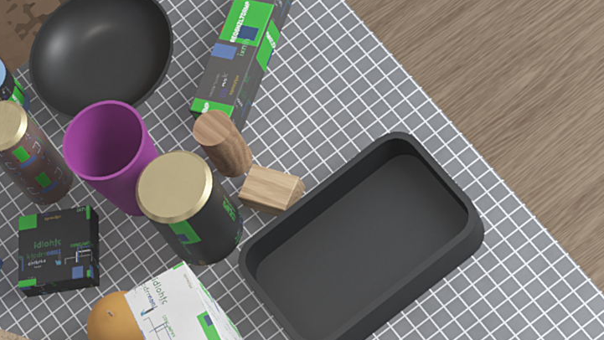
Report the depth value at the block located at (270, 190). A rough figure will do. 2.2 m
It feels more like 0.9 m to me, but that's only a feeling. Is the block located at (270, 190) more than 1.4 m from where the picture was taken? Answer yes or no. yes
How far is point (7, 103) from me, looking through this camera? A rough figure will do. 2.2 m
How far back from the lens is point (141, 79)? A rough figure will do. 2.3 m
